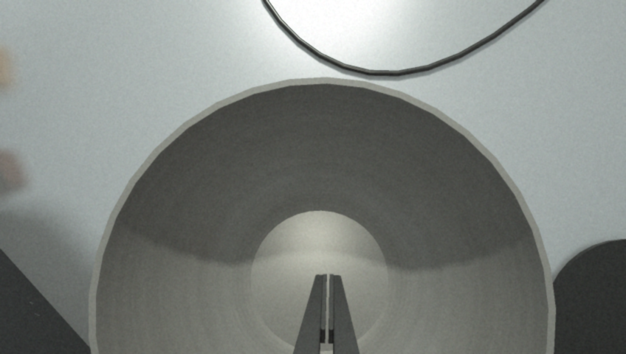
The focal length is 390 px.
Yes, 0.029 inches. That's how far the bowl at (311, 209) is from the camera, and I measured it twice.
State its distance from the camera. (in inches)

Roughly 9 inches. The 0.029 inches figure must have the wrong number or unit.

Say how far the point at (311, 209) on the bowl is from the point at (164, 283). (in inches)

3.4 inches.

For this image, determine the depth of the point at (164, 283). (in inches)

7.7 inches.

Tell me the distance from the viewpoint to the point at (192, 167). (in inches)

7.5 inches.

